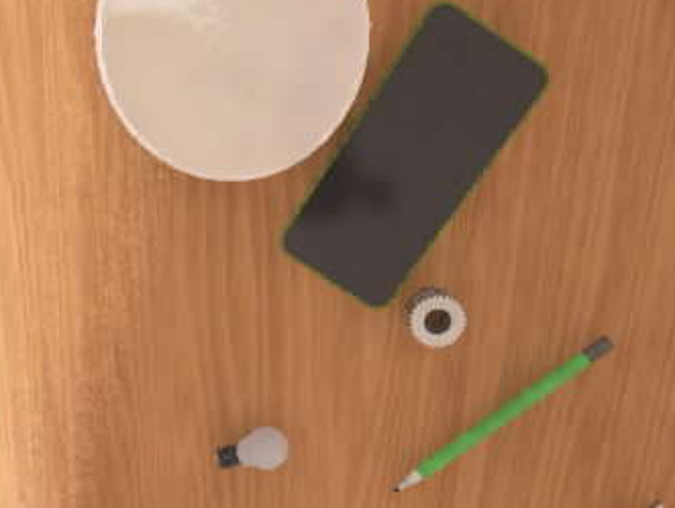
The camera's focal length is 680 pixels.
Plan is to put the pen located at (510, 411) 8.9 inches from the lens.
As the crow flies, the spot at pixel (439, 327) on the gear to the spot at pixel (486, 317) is 1.1 inches.
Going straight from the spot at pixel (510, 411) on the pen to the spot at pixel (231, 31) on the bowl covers 9.9 inches.
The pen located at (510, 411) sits 15.3 inches from the camera.
